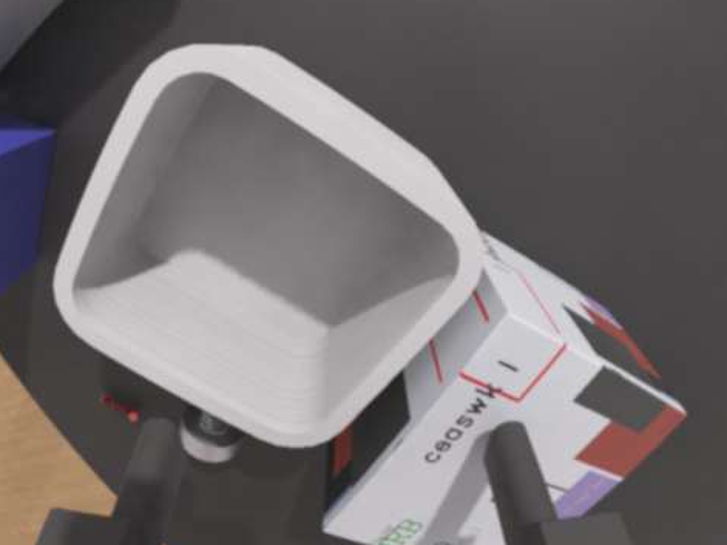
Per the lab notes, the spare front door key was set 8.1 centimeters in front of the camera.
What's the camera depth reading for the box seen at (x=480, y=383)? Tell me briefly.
Measured from the camera, the box seen at (x=480, y=383) is 13 centimeters away.

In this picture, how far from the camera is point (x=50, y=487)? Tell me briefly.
Point (x=50, y=487) sits 152.6 centimeters from the camera.

